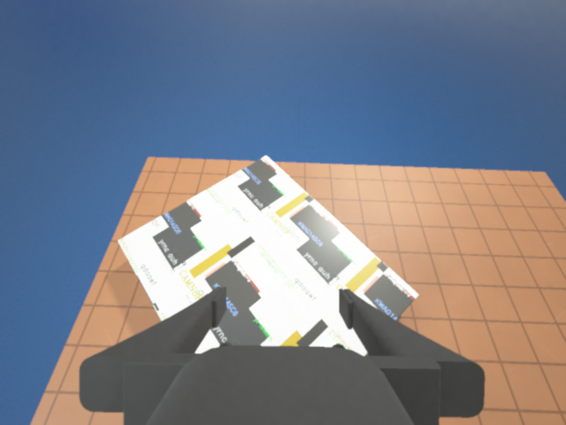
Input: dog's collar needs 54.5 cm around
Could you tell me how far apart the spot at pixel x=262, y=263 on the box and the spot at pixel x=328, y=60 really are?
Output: 228.4 cm
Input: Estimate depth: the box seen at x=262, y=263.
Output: 24.3 cm
